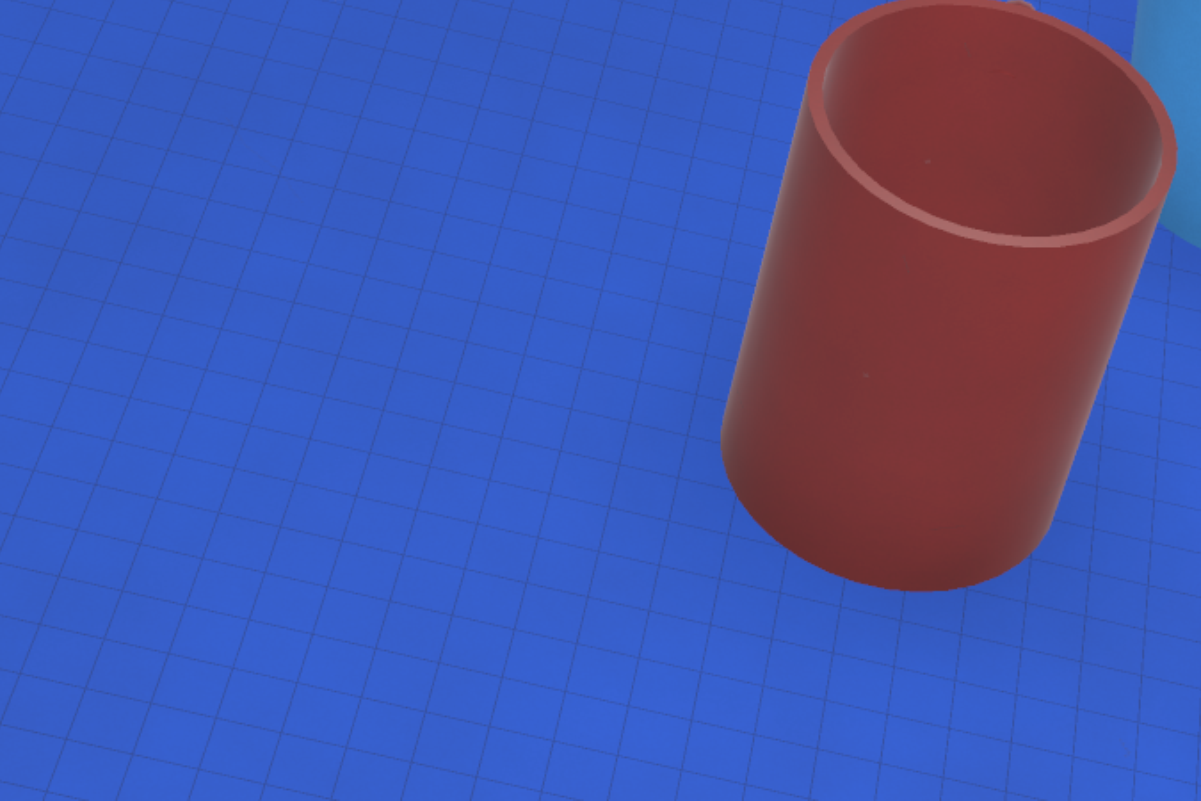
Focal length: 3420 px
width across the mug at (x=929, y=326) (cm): 7
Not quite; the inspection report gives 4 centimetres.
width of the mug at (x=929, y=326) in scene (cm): 4
